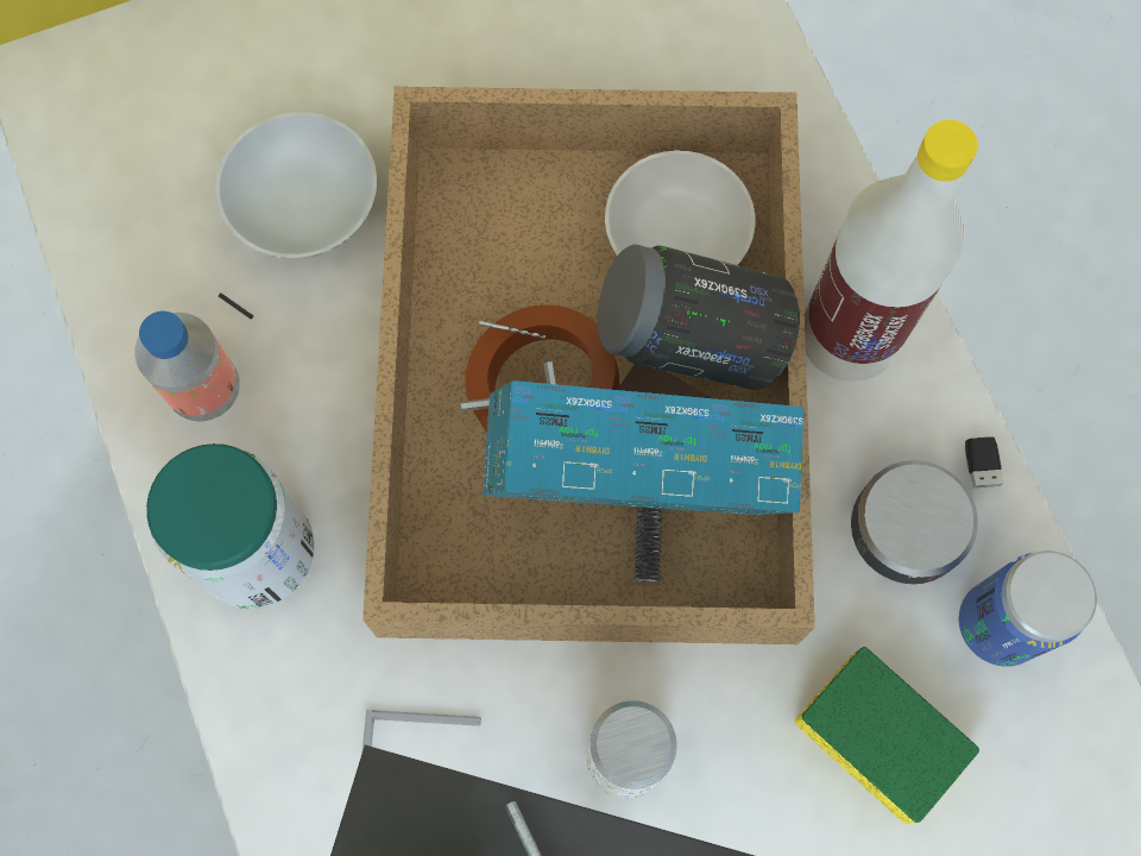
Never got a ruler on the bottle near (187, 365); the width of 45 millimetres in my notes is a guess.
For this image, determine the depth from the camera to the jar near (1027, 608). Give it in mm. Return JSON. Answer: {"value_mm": 913}
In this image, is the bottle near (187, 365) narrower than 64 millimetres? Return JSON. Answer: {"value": true}
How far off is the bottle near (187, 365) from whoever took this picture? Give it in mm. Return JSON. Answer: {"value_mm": 986}
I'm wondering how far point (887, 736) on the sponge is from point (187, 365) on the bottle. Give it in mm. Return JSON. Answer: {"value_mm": 540}
